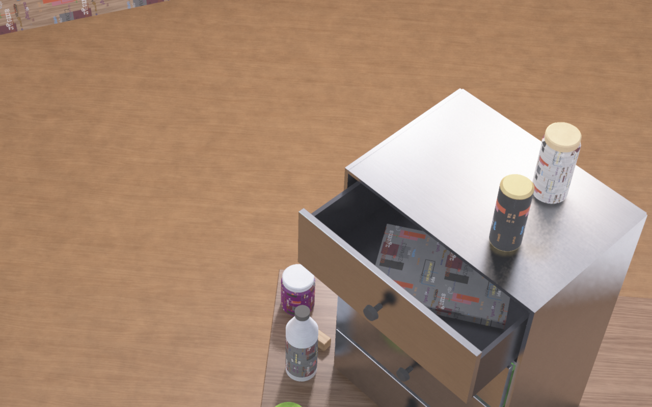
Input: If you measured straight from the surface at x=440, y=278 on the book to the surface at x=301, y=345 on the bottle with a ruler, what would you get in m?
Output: ~0.42 m
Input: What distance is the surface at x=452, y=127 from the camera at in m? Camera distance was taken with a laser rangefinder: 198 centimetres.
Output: 1.98 m
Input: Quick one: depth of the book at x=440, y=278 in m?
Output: ~1.92 m
